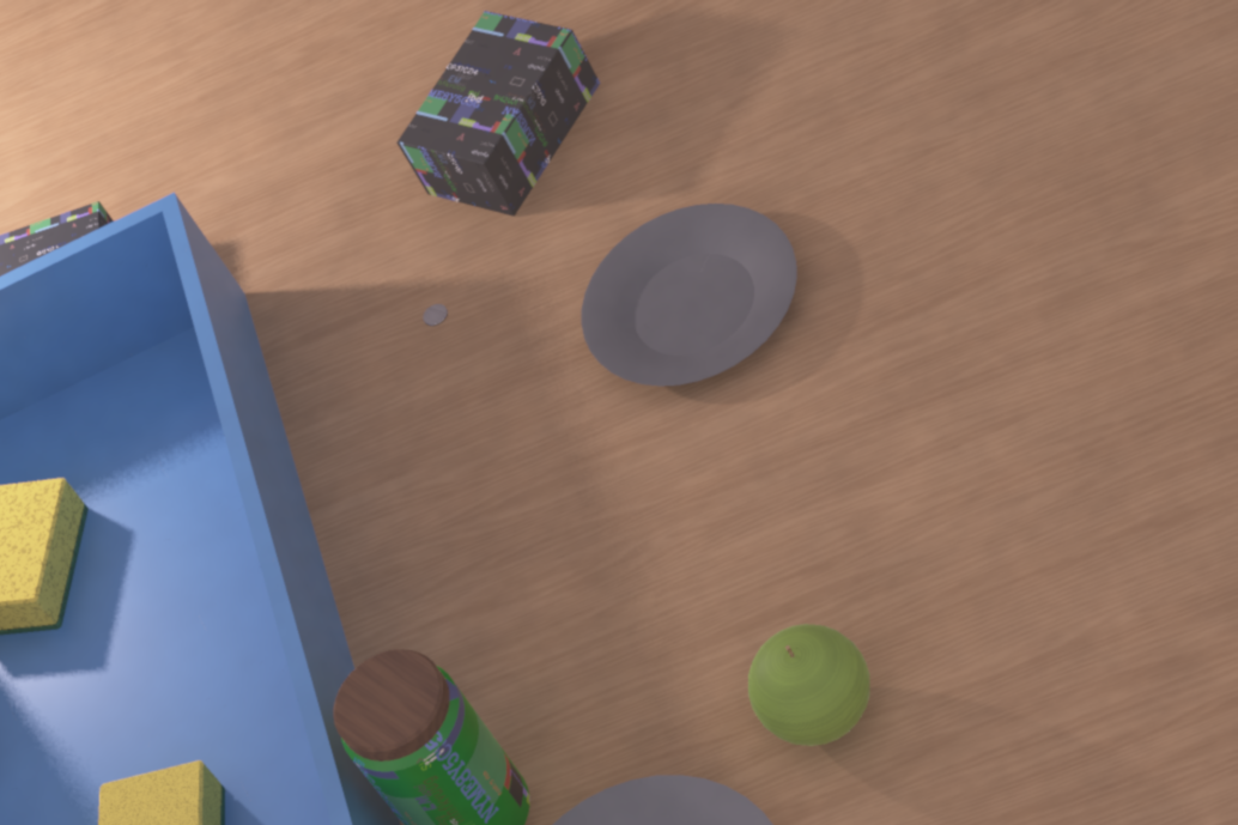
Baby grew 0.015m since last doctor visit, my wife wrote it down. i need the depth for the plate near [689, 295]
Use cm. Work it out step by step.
Physical size ~ 15.3 cm
Endpoints: (588, 344), (790, 243)
Size in pixels = sqrt((790 - 588)**2 + (344 - 243)**2) = 226 px
Focal length ~ 3370 px
Depth = focal length * physical size / size in pixels = 3370 * 15.3 / 226 = 228.1 cm
